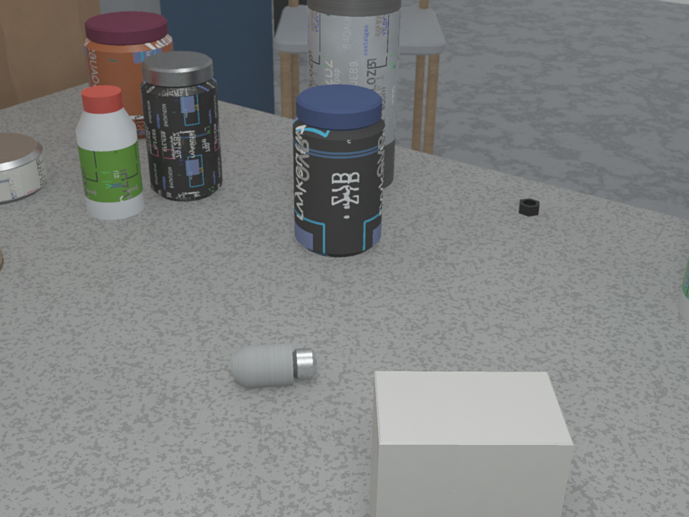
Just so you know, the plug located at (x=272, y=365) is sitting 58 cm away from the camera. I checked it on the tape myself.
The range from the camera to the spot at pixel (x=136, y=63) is 96 cm.
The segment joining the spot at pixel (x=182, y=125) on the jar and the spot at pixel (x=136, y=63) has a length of 19 cm.
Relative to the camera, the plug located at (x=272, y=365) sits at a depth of 58 cm.
